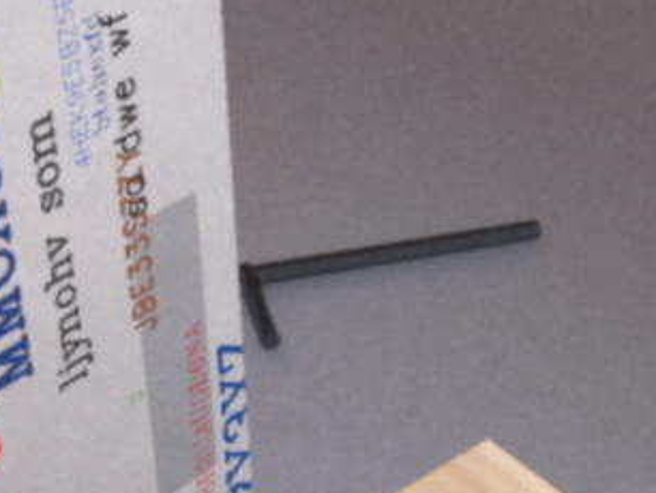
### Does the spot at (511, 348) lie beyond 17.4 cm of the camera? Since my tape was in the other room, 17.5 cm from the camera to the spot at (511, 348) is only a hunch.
Yep.

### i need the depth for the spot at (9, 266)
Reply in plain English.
It's 13.9 cm away.

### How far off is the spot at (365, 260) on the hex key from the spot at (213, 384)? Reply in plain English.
It comes to 9.3 cm.

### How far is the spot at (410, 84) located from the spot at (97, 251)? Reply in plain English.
I'd say 16.7 cm.

